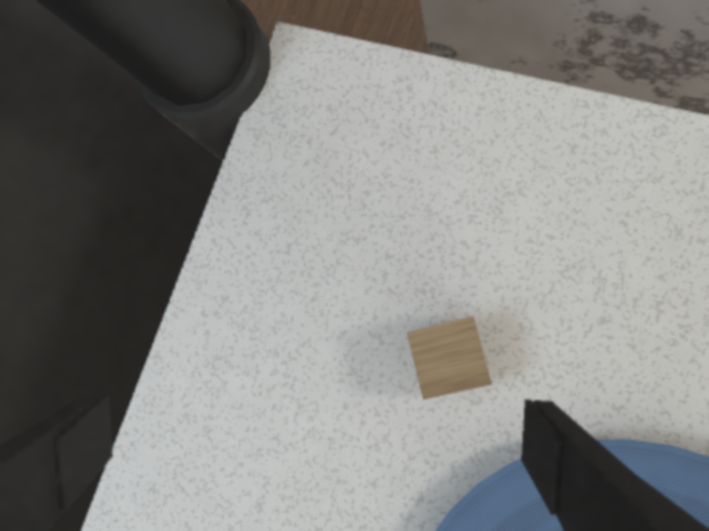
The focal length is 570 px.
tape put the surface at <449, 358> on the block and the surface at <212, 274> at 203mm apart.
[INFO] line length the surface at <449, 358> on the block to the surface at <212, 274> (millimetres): 203
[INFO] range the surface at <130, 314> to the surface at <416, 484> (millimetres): 588
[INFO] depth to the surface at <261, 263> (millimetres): 443
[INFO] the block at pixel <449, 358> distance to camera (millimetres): 357
